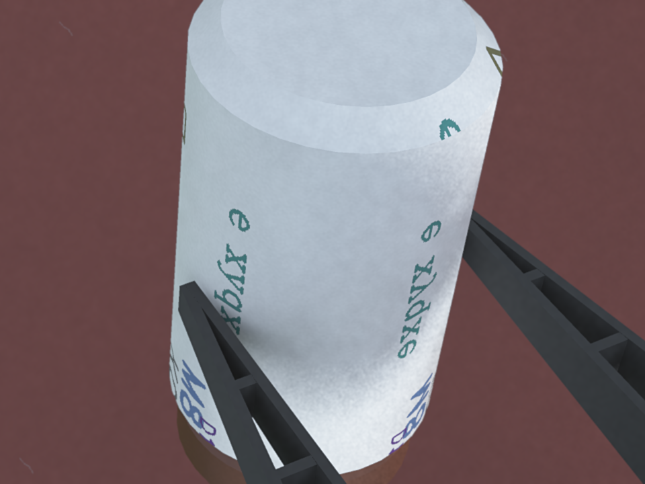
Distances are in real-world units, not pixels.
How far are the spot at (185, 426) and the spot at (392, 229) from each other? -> 9.4 centimetres
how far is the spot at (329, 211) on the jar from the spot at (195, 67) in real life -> 3.7 centimetres
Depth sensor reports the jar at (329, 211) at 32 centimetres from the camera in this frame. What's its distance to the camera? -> 32 centimetres
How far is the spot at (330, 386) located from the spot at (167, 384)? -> 30.9 centimetres
